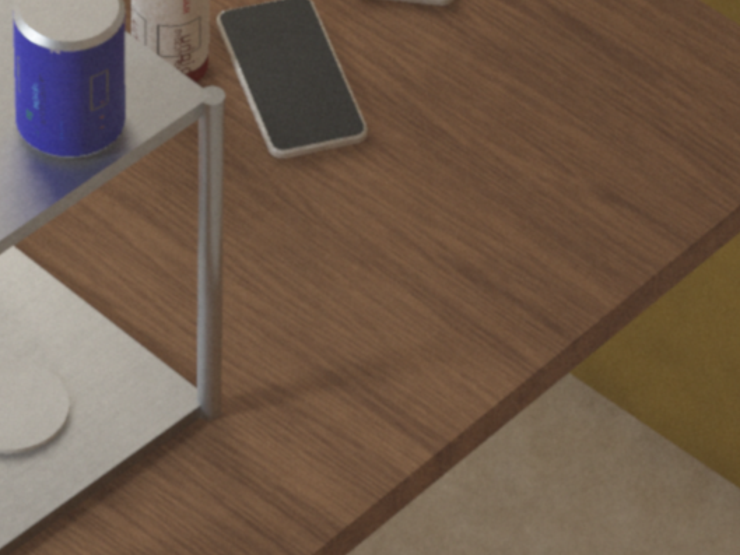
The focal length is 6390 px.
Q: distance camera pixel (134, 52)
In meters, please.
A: 4.33 m
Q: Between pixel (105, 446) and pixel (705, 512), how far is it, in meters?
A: 1.04 m
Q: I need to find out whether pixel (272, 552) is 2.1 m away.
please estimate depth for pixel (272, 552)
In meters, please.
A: 4.46 m
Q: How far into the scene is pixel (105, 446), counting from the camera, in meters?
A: 4.5 m
